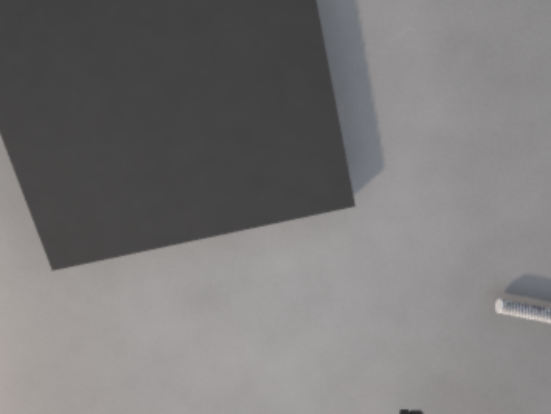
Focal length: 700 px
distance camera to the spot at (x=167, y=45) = 7.8 inches
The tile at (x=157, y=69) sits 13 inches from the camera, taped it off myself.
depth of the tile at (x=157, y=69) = 13 inches
